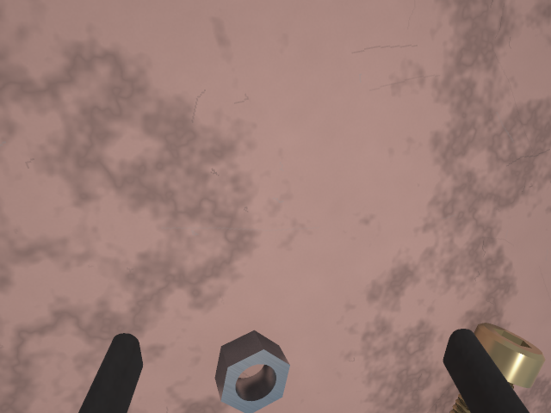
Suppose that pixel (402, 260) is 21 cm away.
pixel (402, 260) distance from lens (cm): 21
